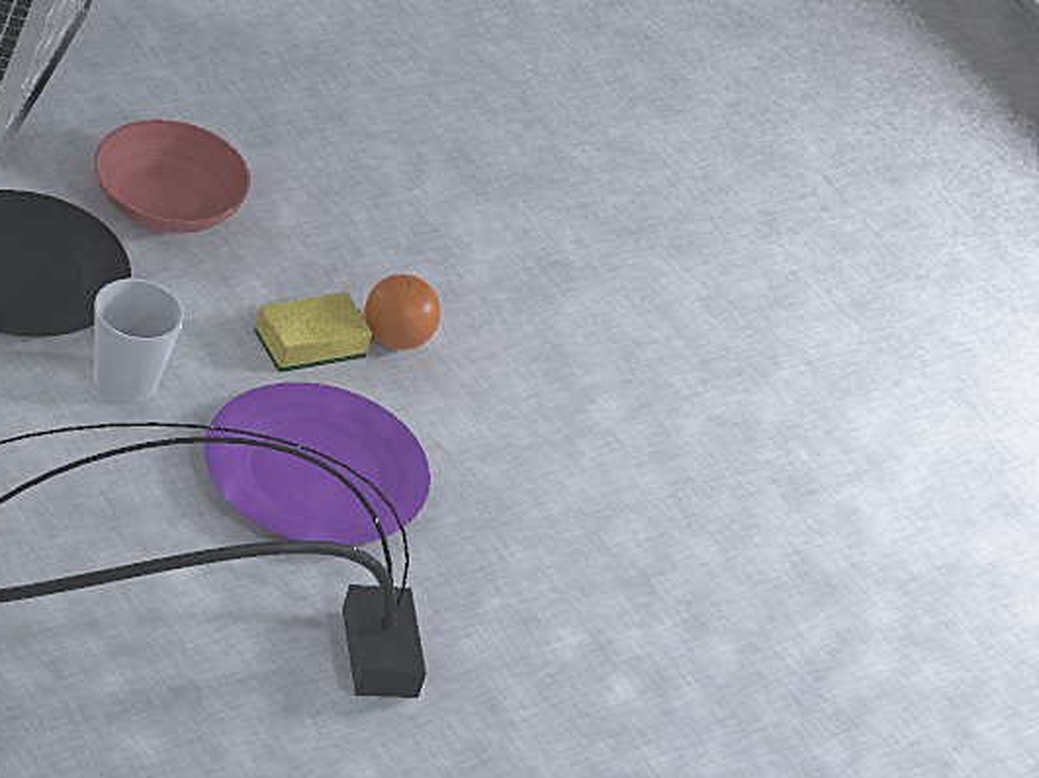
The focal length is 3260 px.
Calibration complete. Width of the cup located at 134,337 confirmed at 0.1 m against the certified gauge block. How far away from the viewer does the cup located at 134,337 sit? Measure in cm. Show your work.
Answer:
Actual size ≈ 10.0 cm (given)
Opposite edges: (94, 342), (175, 342)
Apparent size = 175 − 94 = 81 px
Distance from the camera = focal length × actual size / apparent size = 3260 × 10.0 / 81 = 402.5 cm
